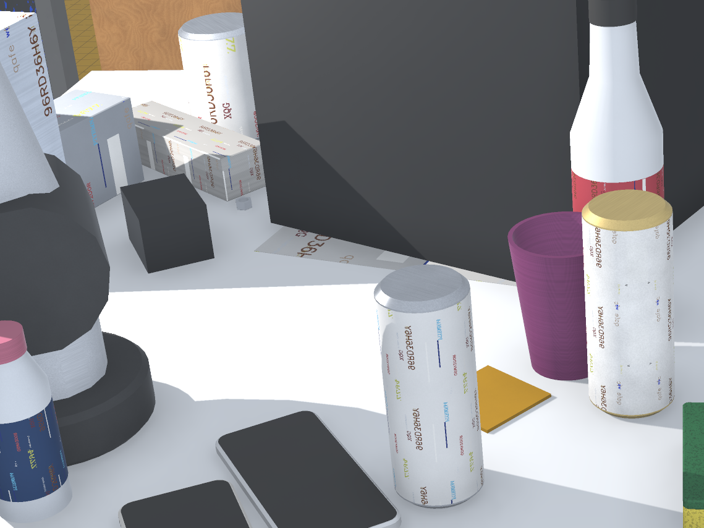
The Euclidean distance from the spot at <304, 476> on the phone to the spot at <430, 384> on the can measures 11.6 centimetres.
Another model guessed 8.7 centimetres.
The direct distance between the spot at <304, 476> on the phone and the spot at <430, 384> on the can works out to 11.6 centimetres.
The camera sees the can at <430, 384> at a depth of 84.4 centimetres.
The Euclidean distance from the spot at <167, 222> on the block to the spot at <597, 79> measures 38 centimetres.
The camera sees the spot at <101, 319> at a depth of 114.4 centimetres.
